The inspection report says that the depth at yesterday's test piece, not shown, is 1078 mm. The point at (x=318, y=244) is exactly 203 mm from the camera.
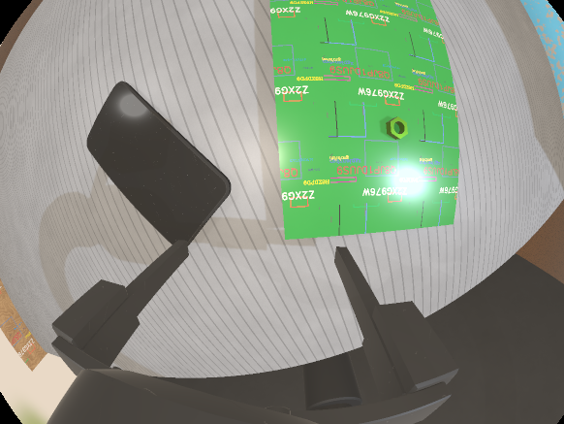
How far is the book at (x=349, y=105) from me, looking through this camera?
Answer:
147 mm
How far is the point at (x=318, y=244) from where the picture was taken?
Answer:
203 mm
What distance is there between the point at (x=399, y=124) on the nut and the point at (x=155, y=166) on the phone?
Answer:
224 mm
